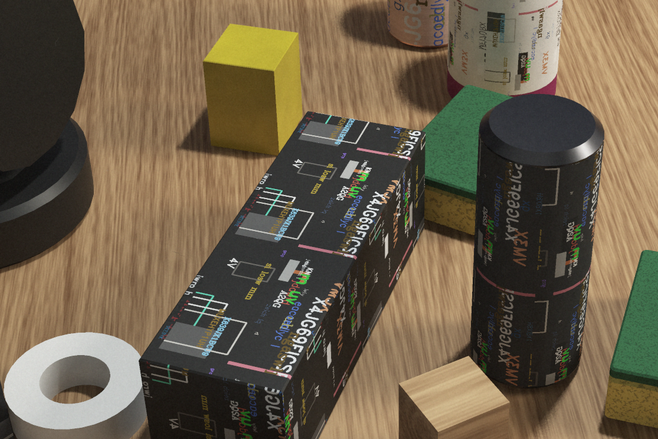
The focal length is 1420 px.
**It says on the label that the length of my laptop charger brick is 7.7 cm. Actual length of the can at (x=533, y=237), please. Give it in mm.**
About 138 millimeters

